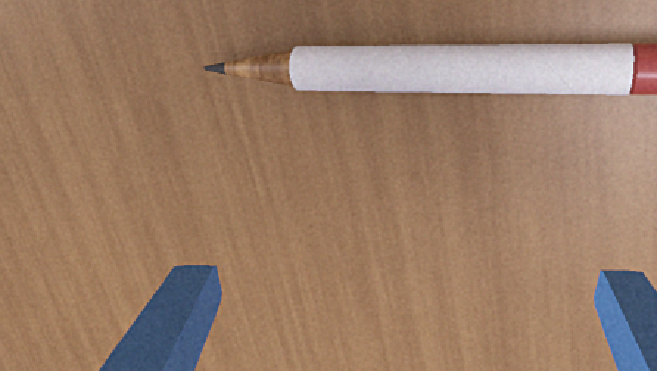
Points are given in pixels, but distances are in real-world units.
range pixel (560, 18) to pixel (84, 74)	15.2 centimeters
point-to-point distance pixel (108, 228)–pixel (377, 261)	10.5 centimeters
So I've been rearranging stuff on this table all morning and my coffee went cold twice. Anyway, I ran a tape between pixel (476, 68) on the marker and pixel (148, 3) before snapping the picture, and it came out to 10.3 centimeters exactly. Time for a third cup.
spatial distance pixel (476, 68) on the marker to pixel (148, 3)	10.3 centimeters
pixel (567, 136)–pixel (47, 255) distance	20.4 centimeters
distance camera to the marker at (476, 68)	13.5 centimeters
